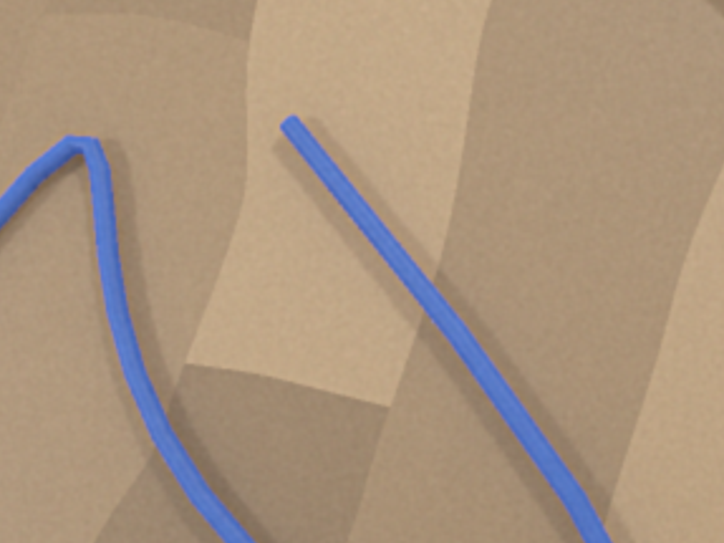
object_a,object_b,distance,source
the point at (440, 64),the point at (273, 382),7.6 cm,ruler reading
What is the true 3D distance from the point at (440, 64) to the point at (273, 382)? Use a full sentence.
The point at (440, 64) and the point at (273, 382) are 7.6 cm apart.
